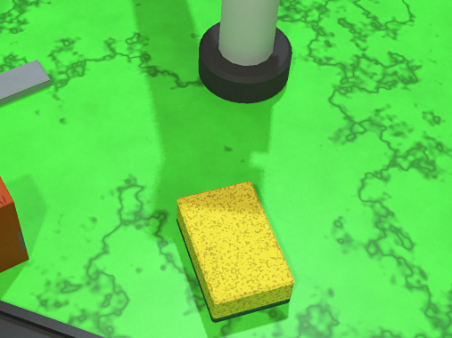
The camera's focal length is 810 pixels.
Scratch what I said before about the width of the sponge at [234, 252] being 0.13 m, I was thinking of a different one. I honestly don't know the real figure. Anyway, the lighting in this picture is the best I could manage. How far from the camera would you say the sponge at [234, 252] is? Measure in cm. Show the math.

Actual size ≈ 6.7 cm
Edge pixels: (192, 265), (275, 235)
Apparent size = √((275 - 192)² + (265 - 235)²) = 88 px
Depth = focal length × actual size / apparent size = 810 × 6.7 / 88 = 61.7 cm
